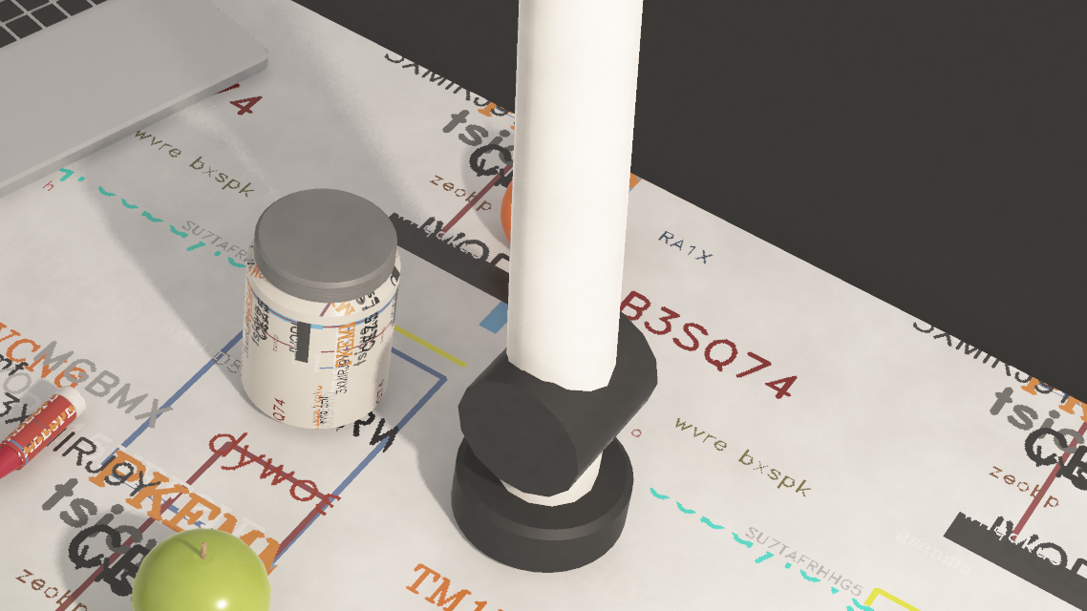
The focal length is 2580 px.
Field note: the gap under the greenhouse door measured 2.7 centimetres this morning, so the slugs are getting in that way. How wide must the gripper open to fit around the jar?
Roughly 8 centimetres
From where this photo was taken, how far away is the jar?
Roughly 134 centimetres
